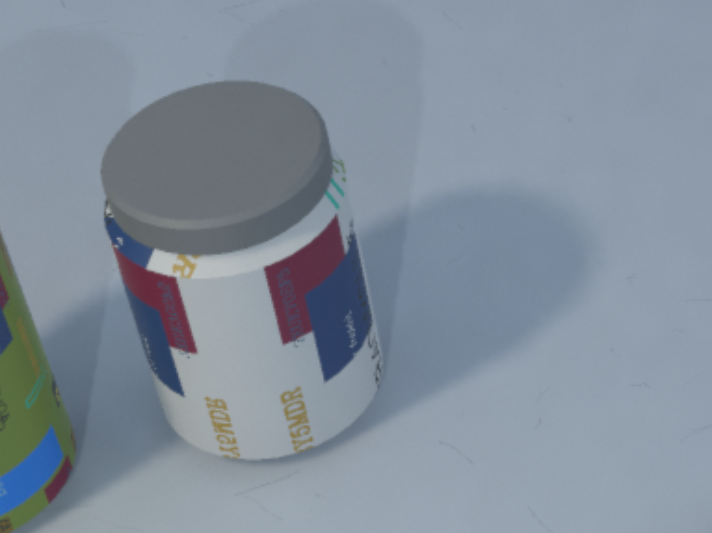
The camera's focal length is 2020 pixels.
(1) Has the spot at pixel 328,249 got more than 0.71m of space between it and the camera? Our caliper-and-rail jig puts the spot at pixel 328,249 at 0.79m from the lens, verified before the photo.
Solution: Yes
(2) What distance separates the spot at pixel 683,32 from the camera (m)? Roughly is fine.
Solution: ~1.03m
